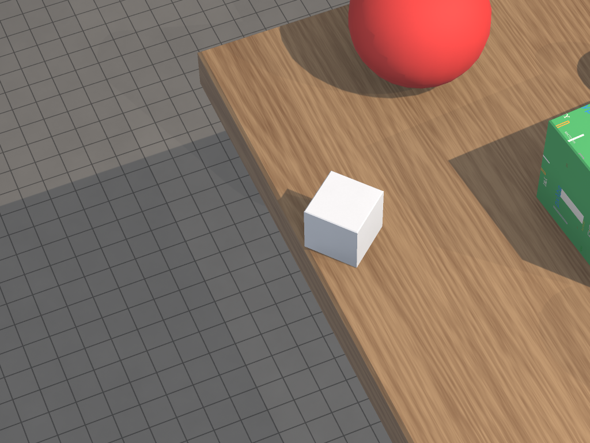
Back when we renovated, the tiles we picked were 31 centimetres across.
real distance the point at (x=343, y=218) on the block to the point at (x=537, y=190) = 11 centimetres
